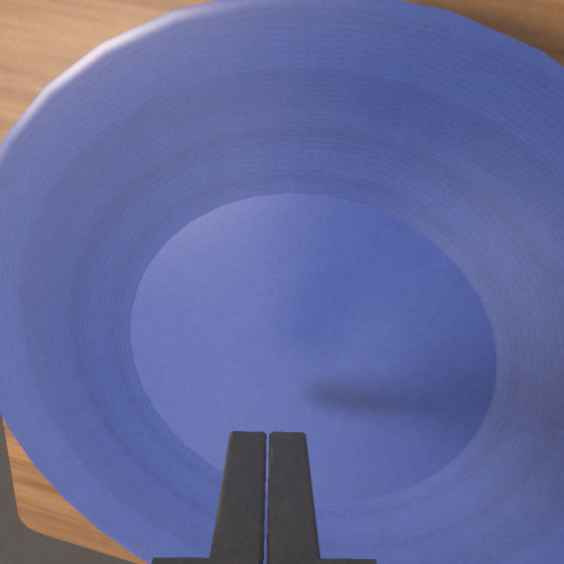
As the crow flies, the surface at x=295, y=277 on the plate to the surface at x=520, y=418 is 8.8 cm.
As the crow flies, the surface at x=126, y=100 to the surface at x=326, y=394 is 11.5 cm.
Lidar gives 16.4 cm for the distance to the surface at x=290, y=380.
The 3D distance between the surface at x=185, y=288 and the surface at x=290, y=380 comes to 5 cm.
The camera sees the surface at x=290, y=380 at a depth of 16.4 cm.
